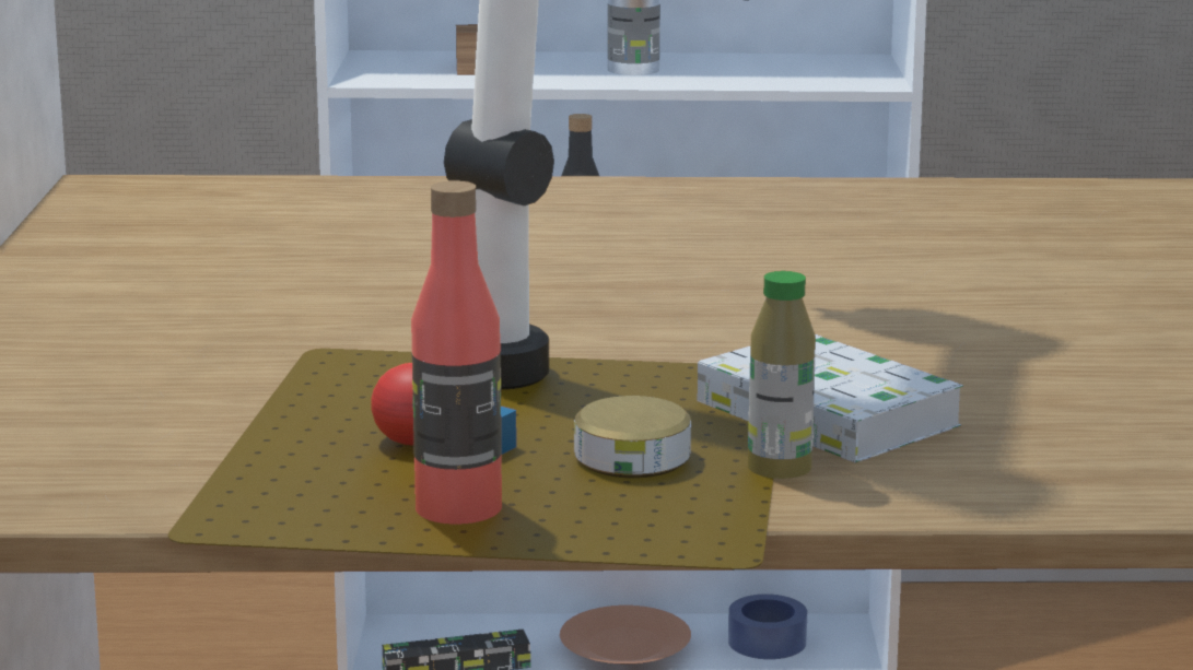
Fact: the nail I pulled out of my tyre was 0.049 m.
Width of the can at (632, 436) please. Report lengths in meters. Approximately 0.08 m.
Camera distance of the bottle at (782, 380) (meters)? Approximately 1.63 m.
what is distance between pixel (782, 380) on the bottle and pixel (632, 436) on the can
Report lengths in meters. Approximately 0.11 m.
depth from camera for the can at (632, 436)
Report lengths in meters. Approximately 1.64 m.
